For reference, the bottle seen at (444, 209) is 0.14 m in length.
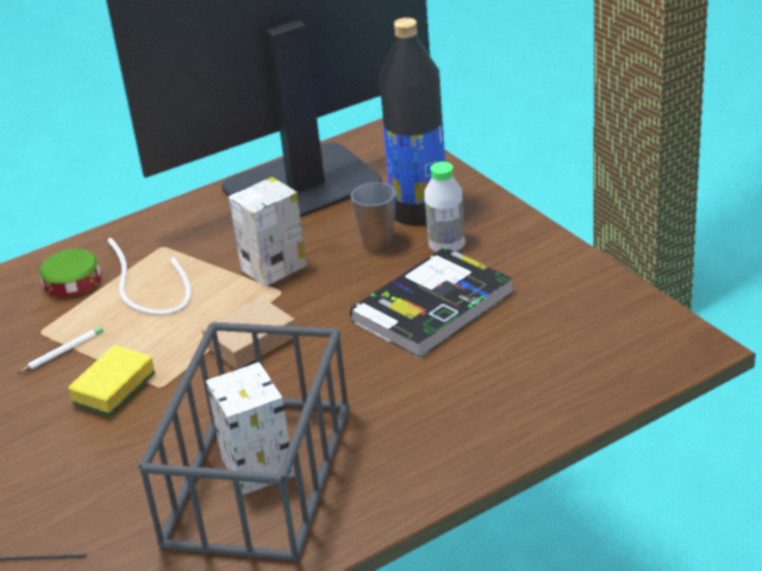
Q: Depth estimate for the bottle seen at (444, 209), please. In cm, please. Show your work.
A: Physical size = 14.0 cm, as given
Opposite edges: (441, 163), (446, 246)
Apparent size = √((446 - 441)² + (246 - 163)²) = 83 px
Focal length ≈ 1390 px
Distance = focal length · physical size / apparent size = 1390 · 14.0 / 83 = 234.5 cm
